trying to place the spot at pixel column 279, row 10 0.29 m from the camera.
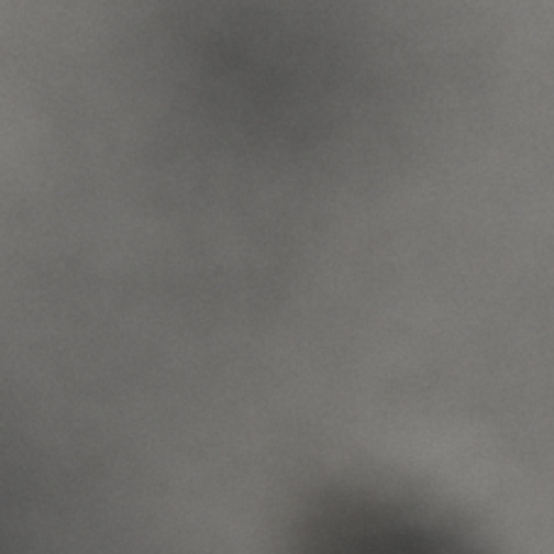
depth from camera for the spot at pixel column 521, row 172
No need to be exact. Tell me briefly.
Somewhere near 0.22 m.
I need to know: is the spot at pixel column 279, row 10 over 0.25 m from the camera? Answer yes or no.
No.
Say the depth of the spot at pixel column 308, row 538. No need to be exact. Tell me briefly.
Looks like 0.25 m.
